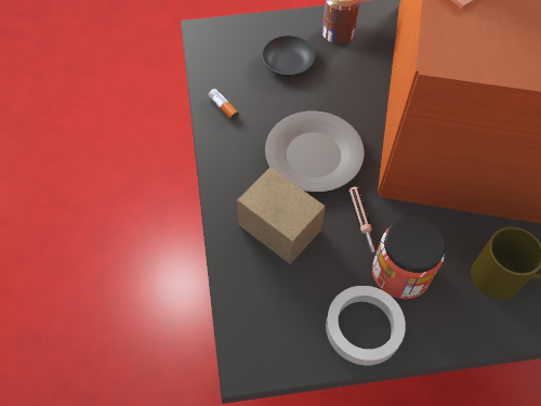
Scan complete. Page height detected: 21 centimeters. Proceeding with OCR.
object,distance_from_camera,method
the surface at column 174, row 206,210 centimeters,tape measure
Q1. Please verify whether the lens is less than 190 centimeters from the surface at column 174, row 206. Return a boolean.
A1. False

